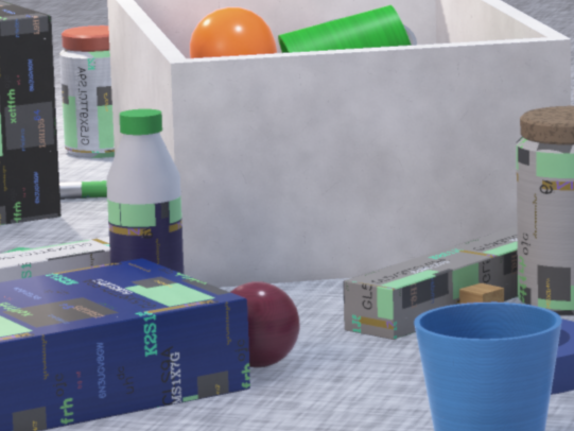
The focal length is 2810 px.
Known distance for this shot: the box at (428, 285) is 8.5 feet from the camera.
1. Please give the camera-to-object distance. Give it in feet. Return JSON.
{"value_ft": 8.5}
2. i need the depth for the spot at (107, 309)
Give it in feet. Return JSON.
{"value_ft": 7.8}
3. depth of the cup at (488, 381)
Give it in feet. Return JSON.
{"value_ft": 7.1}
